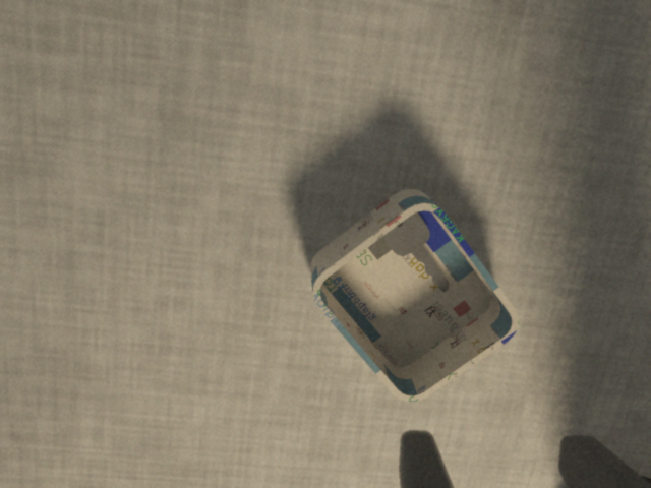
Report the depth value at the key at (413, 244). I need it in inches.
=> 12 in.
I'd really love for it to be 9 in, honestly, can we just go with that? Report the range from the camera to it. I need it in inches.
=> 12 in.
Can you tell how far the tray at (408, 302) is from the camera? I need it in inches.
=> 12.5 in.
